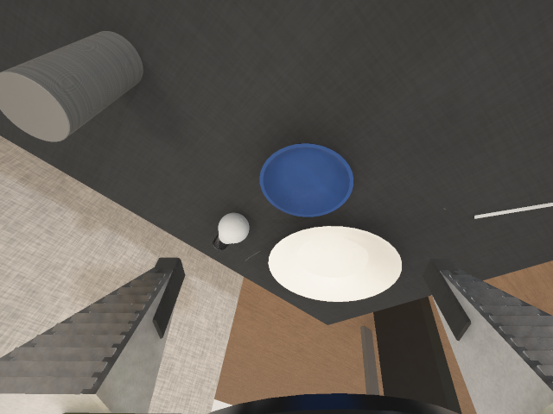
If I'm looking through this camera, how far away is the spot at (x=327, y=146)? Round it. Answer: 23 centimeters.
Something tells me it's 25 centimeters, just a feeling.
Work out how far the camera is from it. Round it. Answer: 23 centimeters.
